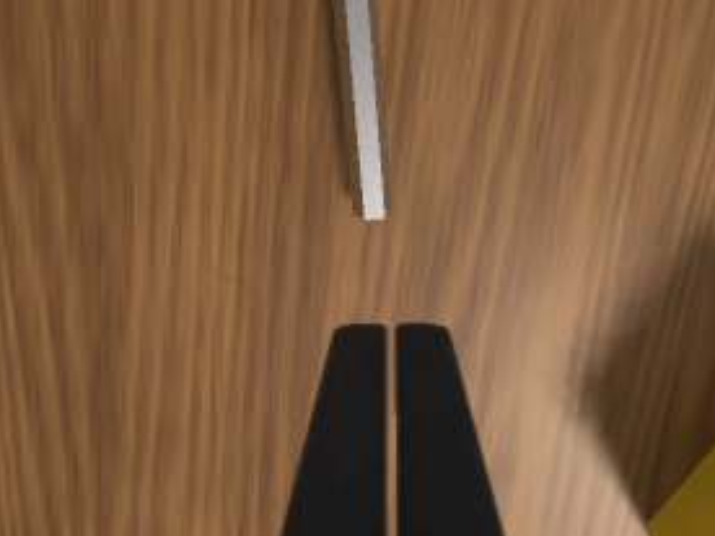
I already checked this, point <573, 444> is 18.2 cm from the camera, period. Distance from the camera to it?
18.2 cm
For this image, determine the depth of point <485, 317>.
Roughly 16.6 cm
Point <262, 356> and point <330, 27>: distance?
Roughly 6.4 cm
